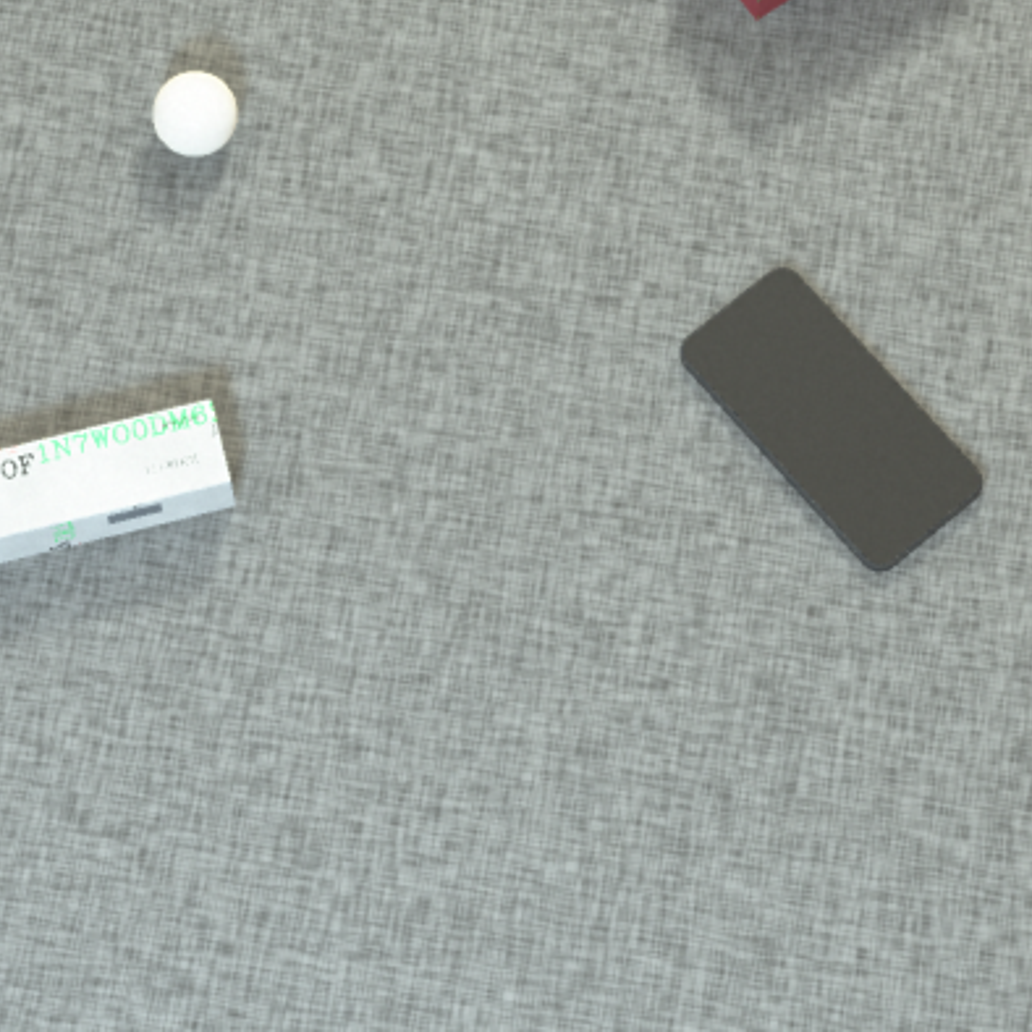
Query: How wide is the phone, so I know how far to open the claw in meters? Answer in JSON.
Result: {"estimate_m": 0.07}
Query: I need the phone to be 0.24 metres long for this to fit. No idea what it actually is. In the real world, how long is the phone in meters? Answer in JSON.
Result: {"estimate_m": 0.16}
